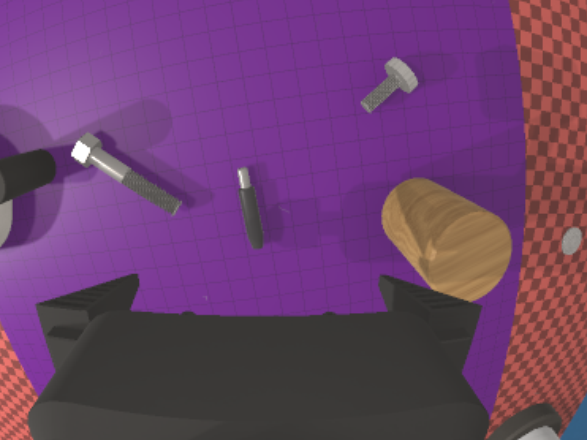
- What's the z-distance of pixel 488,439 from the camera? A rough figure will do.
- around 11 in
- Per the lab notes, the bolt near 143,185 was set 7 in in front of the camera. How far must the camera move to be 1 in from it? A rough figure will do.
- 6 in
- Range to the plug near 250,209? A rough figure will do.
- around 7 in
